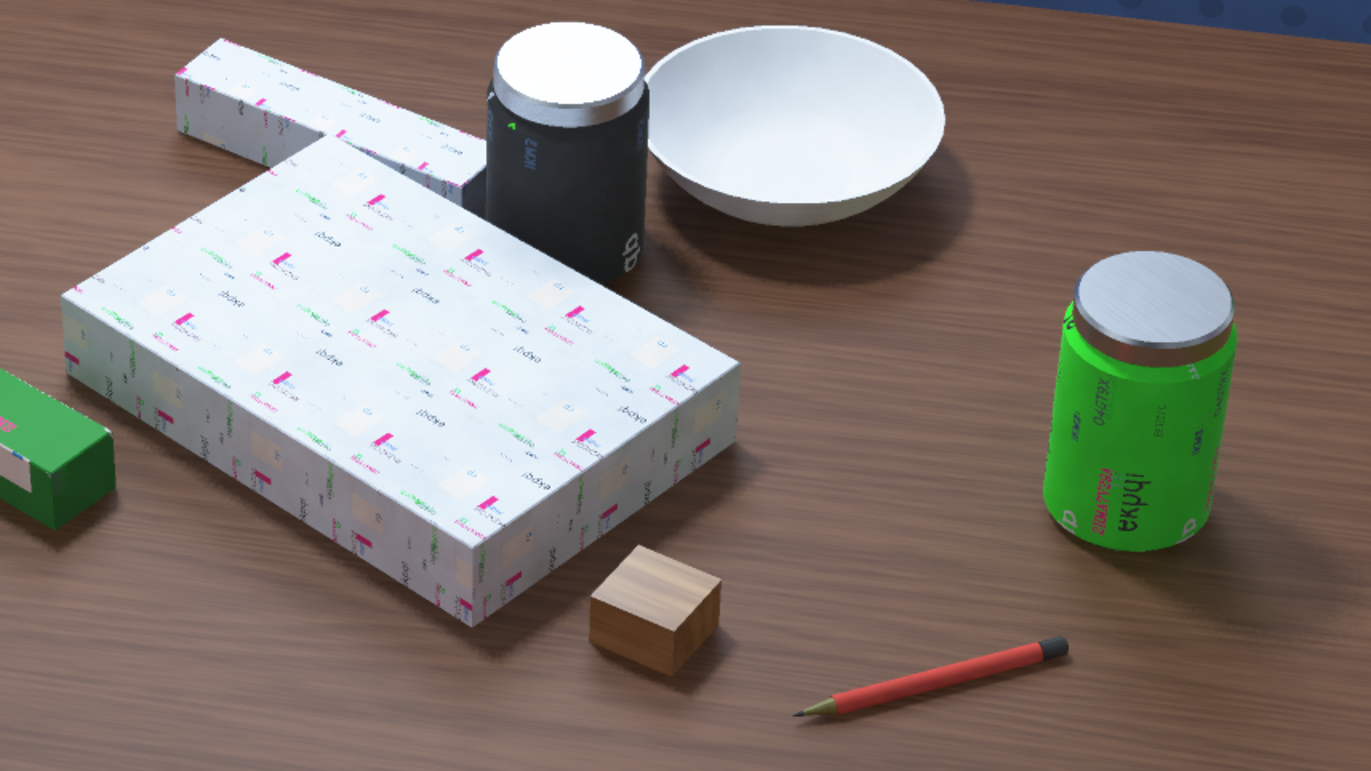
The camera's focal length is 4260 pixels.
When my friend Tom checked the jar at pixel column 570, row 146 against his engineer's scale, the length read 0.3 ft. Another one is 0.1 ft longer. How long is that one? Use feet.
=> 0.4
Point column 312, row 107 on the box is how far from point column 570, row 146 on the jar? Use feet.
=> 0.5
